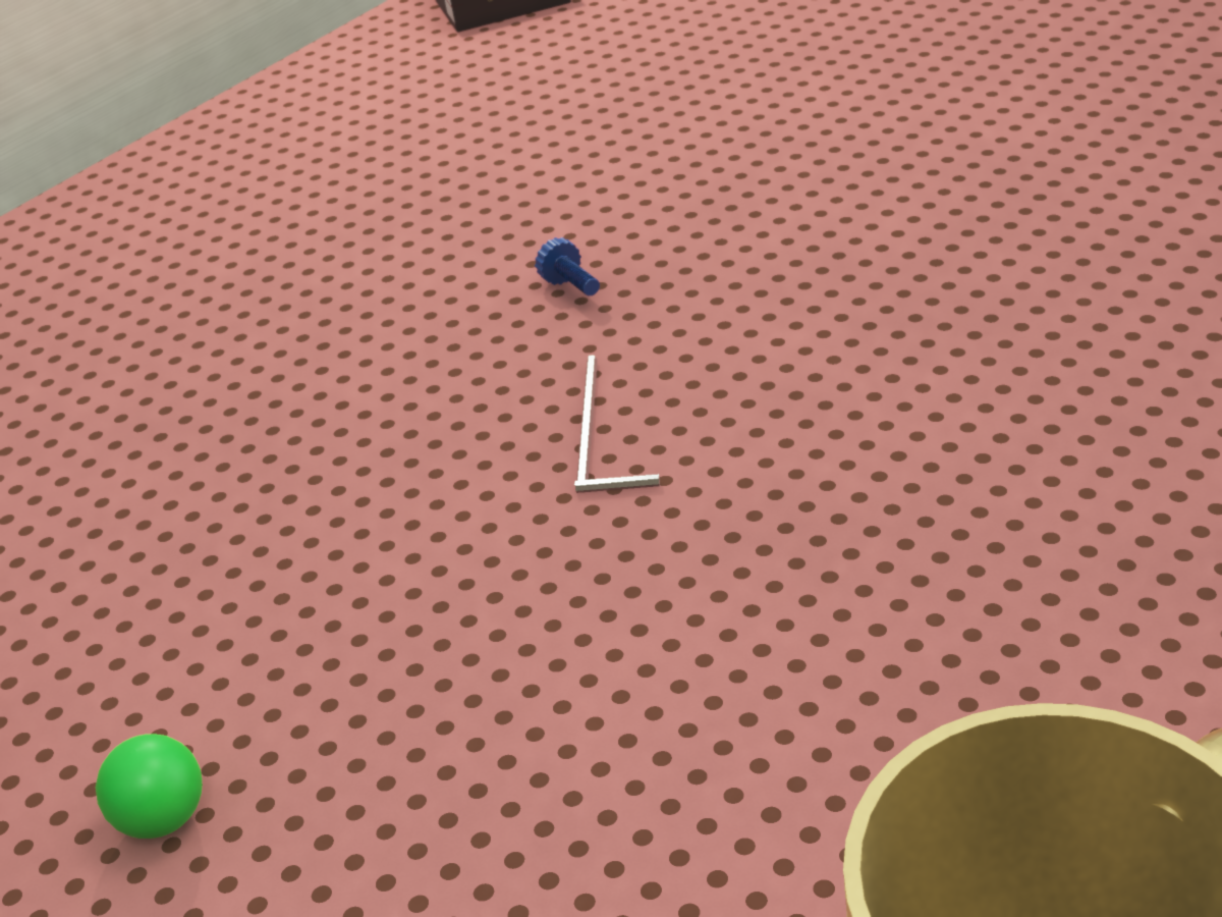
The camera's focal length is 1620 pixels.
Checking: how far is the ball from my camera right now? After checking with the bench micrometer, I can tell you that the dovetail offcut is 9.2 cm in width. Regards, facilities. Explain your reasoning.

Physical span ≈ 2.9 cm
Opposite edges: (96, 786), (202, 786)
Span in pixels = 202 − 96 = 106 px
Depth = focal length × physical span ÷ span in pixels = 1620 × 2.9 ÷ 106 = 44.3 cm
